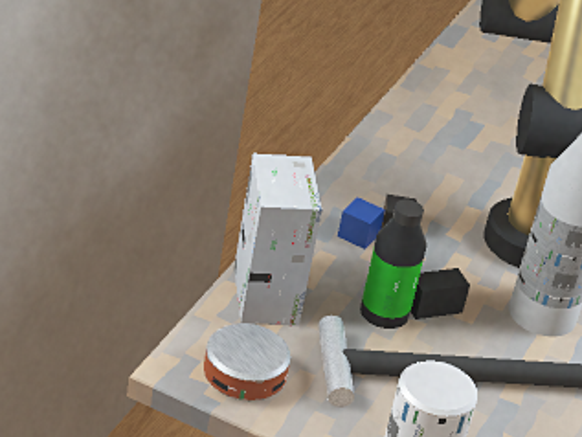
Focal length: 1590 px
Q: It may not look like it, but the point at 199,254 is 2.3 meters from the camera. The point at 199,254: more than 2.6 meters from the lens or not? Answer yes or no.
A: No.
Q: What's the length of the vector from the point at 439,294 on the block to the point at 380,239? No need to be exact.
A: 0.1 meters.
